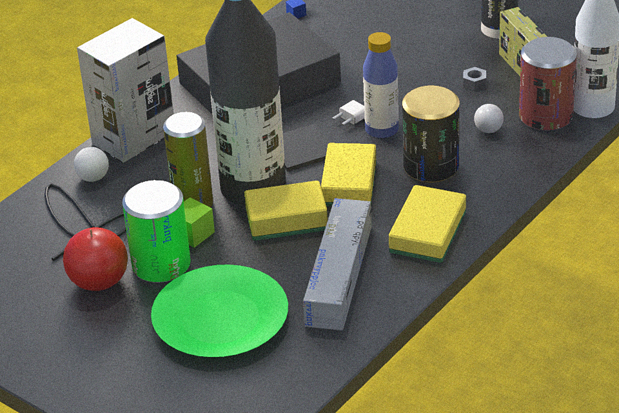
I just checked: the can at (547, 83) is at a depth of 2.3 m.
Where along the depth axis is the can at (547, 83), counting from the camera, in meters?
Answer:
Based on your figure, 2.3 m.
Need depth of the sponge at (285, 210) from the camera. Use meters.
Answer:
Depth: 2.19 m.
